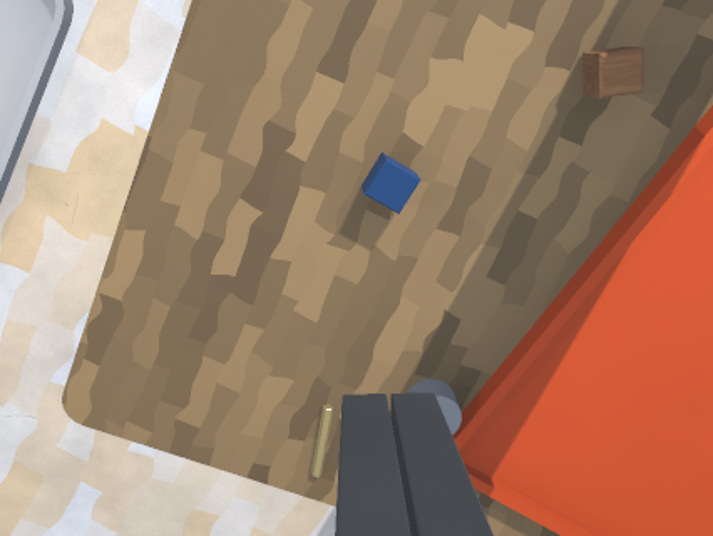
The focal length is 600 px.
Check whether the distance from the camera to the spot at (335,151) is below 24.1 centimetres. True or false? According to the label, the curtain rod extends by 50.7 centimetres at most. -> false
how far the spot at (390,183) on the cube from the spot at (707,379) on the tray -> 24.4 centimetres
